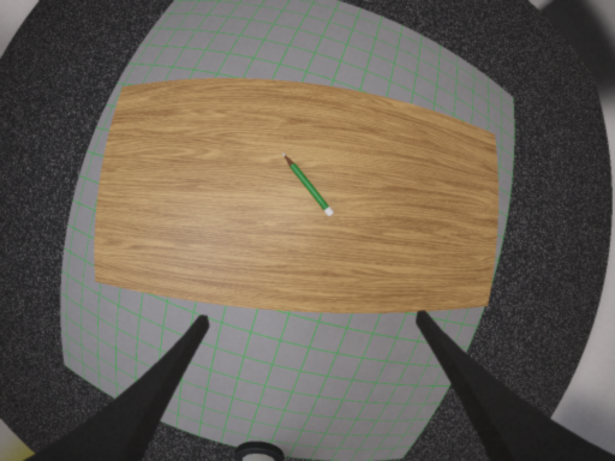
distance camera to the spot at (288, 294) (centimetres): 32
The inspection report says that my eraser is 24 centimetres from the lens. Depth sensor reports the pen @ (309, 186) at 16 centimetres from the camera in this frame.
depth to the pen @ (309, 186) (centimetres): 16
